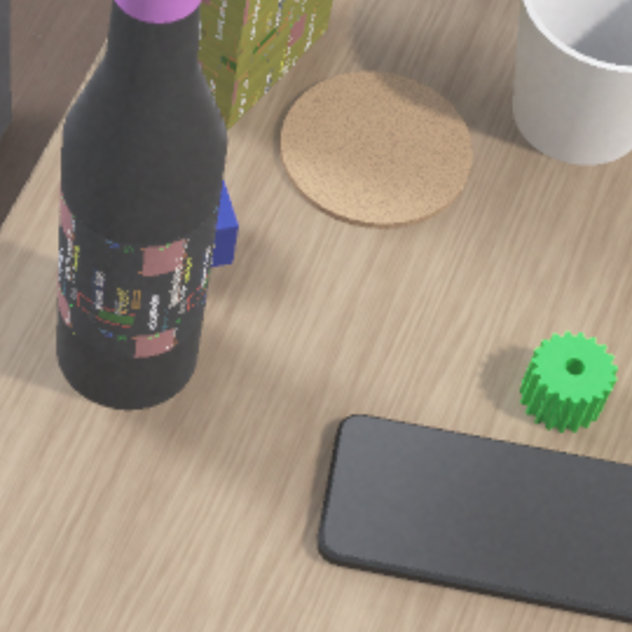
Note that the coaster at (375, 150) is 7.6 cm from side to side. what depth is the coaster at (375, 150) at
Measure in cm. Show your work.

Physical span: about 7.6 cm (given)
Endpoints: (282, 149), (471, 149)
Span in pixels = 471 - 282 = 189 px
Focal length: about 1990 px
Distance = focal length * physical span / span in pixels = 1990 * 7.6 / 189 = 80.0 cm
